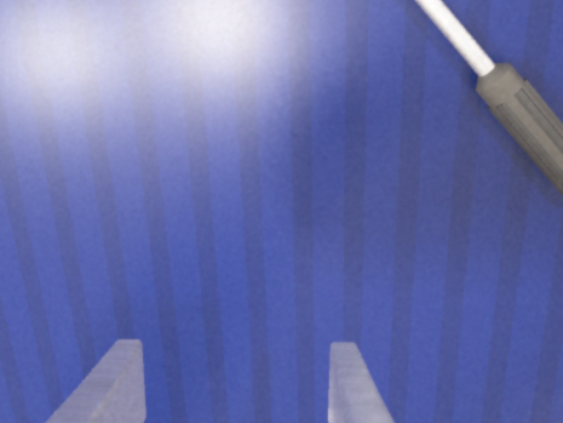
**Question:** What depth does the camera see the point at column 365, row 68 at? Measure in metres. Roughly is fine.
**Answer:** 0.19

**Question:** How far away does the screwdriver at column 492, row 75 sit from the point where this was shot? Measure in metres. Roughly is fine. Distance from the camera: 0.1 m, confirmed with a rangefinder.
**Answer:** 0.1

